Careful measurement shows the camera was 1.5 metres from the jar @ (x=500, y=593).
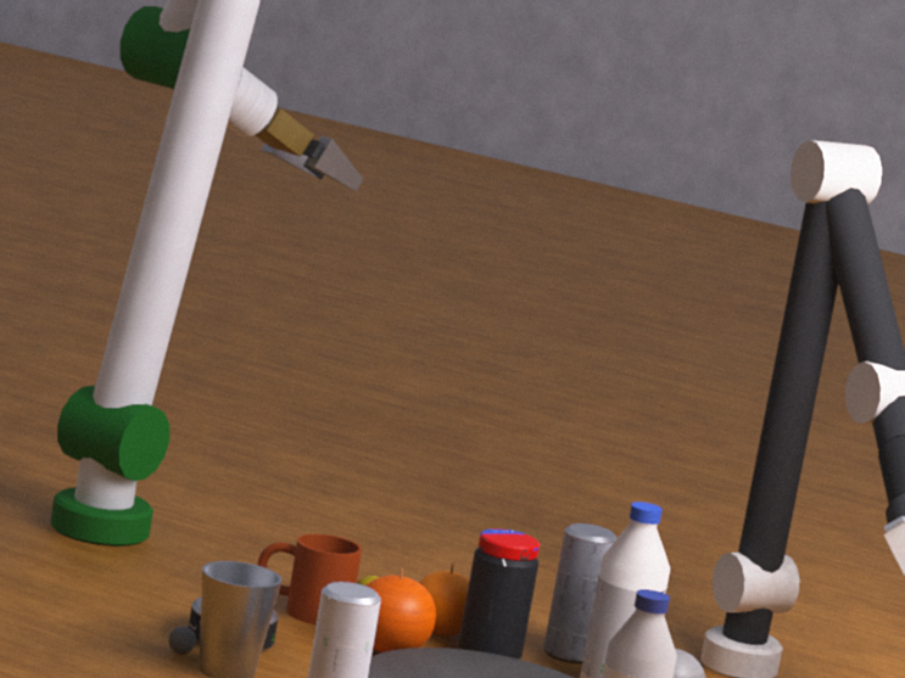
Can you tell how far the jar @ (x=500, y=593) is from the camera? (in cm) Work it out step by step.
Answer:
Depth ≈ 150.0 cm (as stated)
No estimate is needed, so the answer is 150.0 cm.
